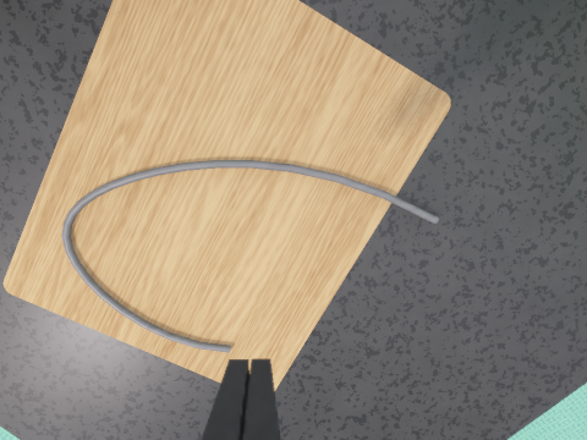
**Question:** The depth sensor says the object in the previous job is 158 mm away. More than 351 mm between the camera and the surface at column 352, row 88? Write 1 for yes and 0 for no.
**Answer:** 0

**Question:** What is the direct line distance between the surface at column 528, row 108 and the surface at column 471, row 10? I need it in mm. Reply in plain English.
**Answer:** ~80 mm

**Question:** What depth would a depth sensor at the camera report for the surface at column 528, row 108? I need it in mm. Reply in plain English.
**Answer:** I'd say 256 mm.

